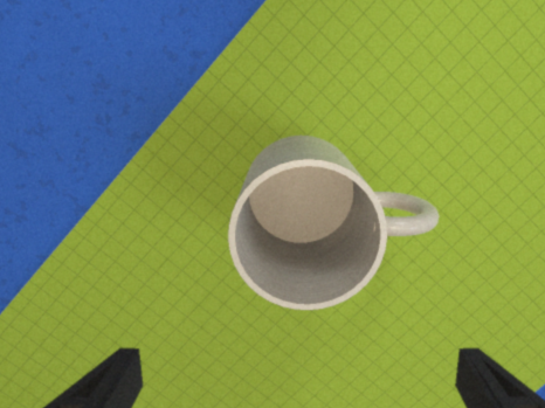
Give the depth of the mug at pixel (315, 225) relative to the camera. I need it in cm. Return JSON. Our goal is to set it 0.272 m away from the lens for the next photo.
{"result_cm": 31.6}
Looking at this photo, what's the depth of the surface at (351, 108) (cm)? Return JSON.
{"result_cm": 30}
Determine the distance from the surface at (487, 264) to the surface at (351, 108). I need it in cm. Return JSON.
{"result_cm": 14.8}
